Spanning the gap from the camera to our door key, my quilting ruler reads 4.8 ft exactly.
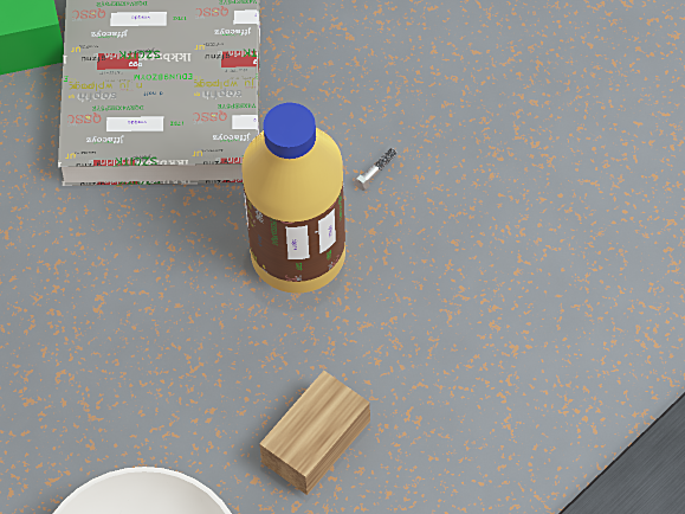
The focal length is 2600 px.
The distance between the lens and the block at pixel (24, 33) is 5 ft.
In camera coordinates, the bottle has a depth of 5 ft.
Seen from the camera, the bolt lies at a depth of 5 ft.
